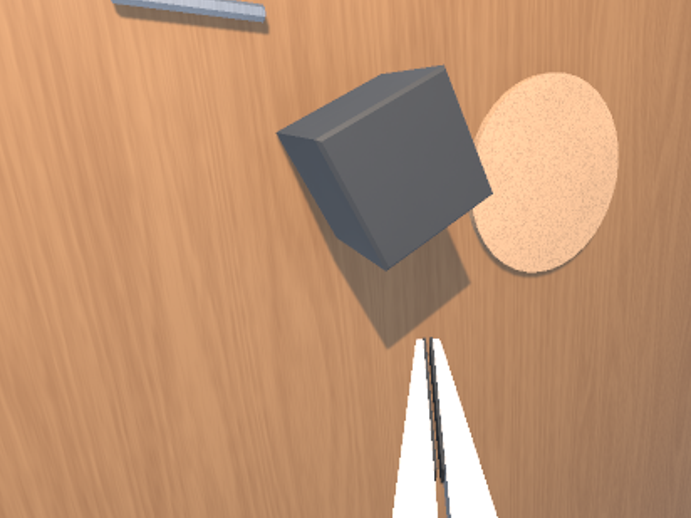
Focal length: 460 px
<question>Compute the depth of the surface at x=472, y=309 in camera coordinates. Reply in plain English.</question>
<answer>It's 222 millimeters away.</answer>
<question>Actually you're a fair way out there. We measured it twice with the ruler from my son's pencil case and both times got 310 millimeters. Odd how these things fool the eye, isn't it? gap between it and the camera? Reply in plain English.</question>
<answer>It's 310 millimeters.</answer>
